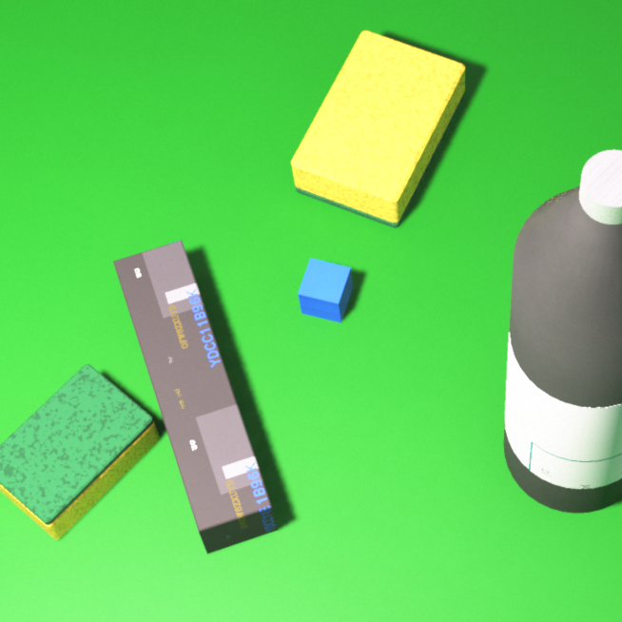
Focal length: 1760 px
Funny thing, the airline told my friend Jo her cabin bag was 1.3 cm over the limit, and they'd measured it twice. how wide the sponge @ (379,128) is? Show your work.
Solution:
Depth ≈ 114.6 cm
Edges: (324, 100), (435, 155)
Span in the image = √((435 − 324)² + (155 − 100)²) = 124 px
Real span = depth × span in the image / focal length = 114.6 × 124 / 1760 = 8.1 cm
